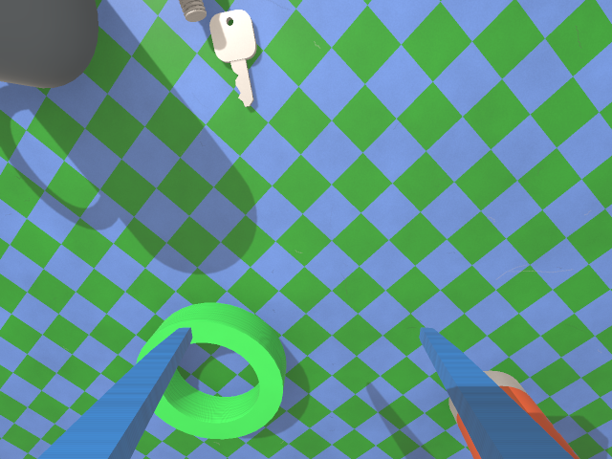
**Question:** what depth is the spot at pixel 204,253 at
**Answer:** 21 centimetres

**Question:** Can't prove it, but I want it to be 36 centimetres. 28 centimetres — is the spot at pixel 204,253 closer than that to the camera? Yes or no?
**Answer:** yes

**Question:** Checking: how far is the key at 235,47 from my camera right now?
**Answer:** 17 centimetres

